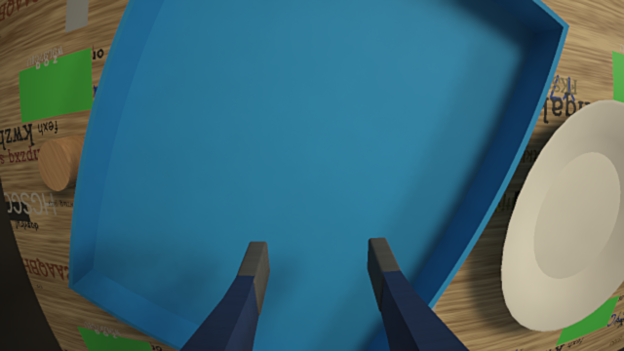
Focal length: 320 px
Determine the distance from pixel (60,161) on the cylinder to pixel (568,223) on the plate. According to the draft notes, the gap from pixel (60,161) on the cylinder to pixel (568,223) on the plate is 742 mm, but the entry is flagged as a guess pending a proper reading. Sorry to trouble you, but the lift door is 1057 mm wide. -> 388 mm
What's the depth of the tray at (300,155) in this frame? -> 192 mm
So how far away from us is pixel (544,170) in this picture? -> 178 mm
